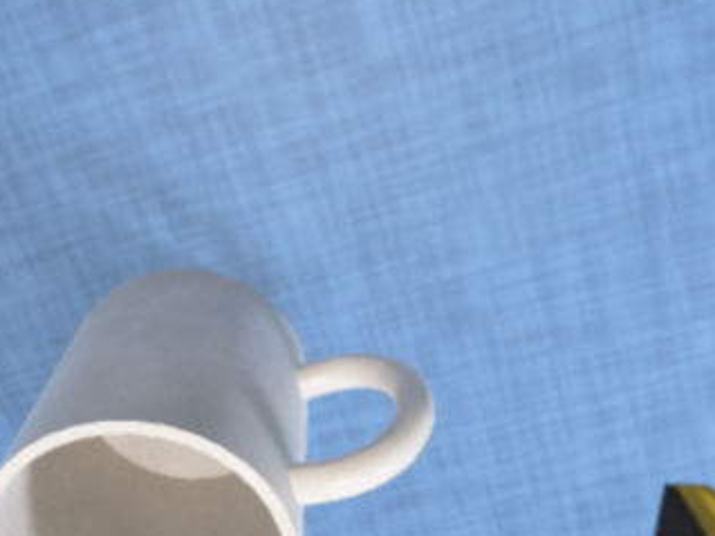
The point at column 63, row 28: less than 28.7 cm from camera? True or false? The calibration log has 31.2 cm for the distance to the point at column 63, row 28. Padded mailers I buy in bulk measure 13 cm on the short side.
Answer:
false
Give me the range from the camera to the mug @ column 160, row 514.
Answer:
34.6 cm
